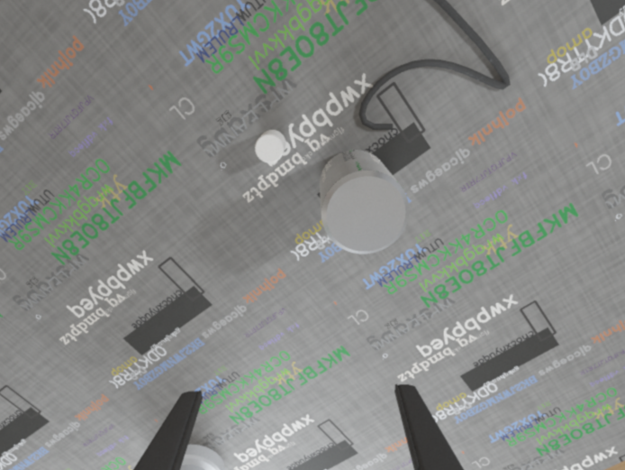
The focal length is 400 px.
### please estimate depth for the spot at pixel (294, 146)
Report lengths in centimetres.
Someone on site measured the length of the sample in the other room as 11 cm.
42.3 cm

